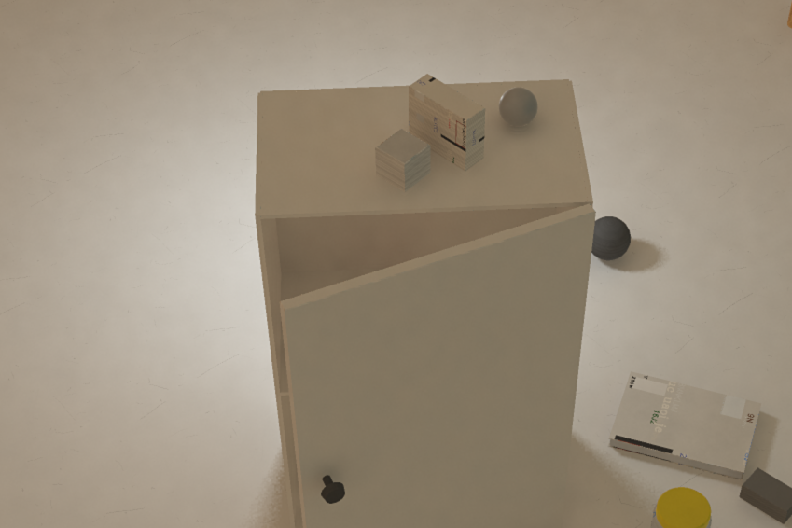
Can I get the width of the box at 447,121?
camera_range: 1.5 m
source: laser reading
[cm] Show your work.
Distance from the camera = 150.0 cm, as given
Edges: (408, 99), (483, 144)
Span in pixels = √((483 - 408)² + (144 - 99)²) = 87 px
Focal length ≈ 1590 px
Actual span = distance from the camera · span in pixels / focal length = 150.0 · 87 / 1590 = 8.2 cm
